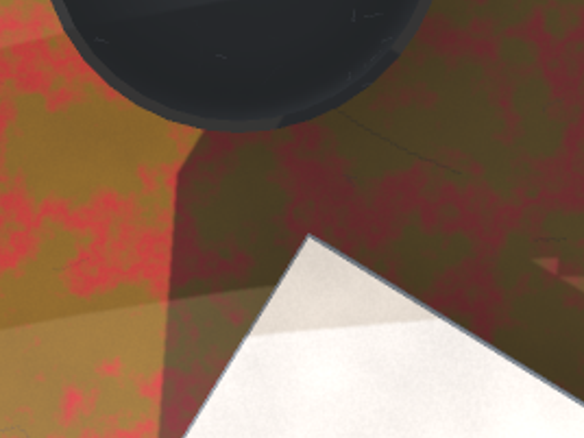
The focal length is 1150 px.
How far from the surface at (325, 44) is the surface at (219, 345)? 8.6 centimeters
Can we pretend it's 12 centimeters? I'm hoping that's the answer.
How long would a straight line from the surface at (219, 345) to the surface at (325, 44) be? 8.6 centimeters
